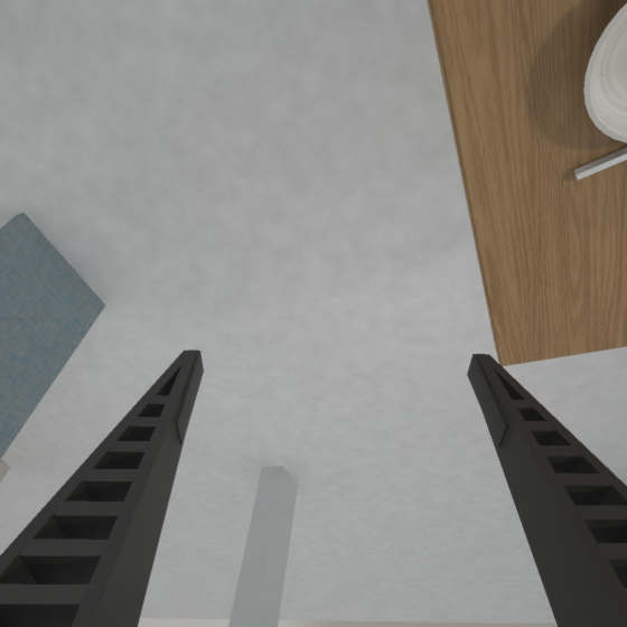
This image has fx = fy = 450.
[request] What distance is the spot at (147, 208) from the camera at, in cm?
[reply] about 140.2 cm
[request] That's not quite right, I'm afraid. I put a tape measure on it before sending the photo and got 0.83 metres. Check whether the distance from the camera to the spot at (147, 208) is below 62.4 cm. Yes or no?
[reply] no
